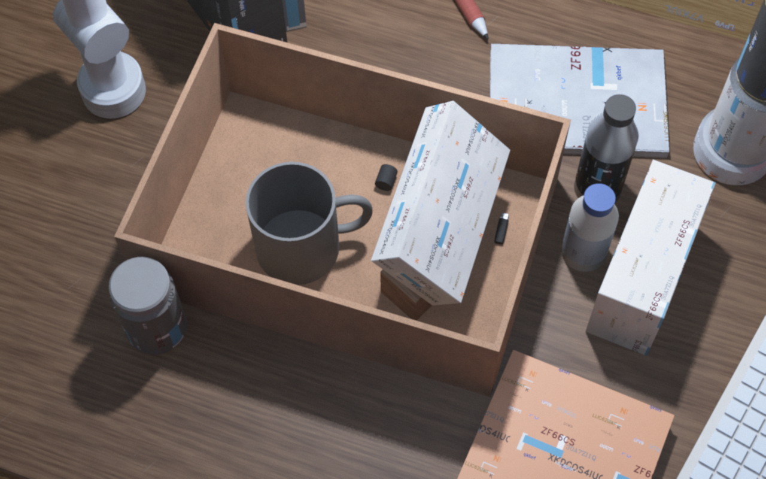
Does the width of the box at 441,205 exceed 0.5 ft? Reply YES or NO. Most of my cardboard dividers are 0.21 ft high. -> NO
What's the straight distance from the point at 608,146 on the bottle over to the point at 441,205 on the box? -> 0.6 ft
